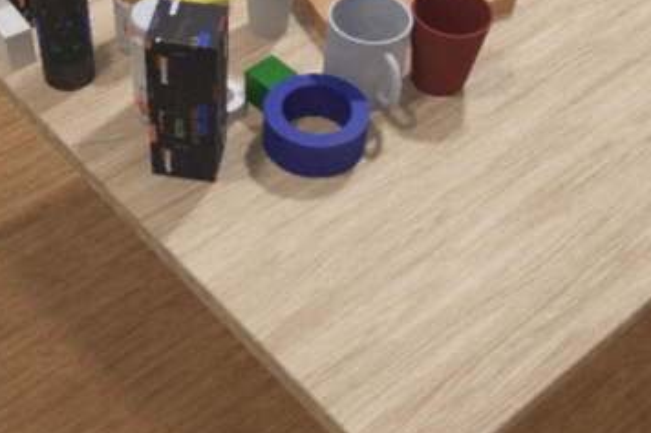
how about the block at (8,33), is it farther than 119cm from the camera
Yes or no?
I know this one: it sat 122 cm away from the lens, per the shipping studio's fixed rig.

Yes

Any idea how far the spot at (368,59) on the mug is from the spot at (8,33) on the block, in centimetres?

I get 42.1cm.

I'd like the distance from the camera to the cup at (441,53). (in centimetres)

118.7cm.

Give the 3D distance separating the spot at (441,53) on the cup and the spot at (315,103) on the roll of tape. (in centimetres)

15.4cm

